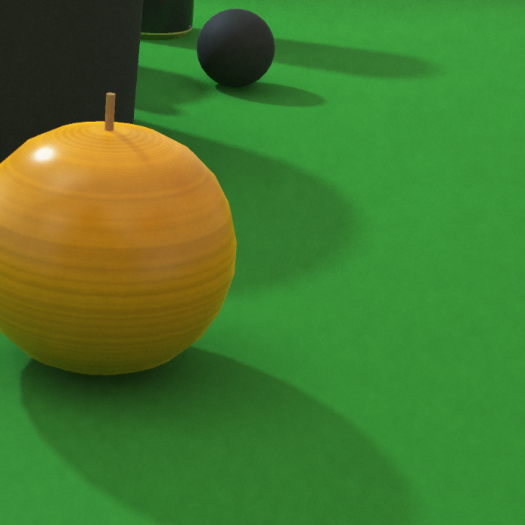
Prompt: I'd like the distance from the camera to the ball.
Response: Around 70 centimetres.

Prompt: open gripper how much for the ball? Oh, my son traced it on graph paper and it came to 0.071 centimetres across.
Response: It looks closer to 4 centimetres, so I'd double-check that 0.071 centimetres.

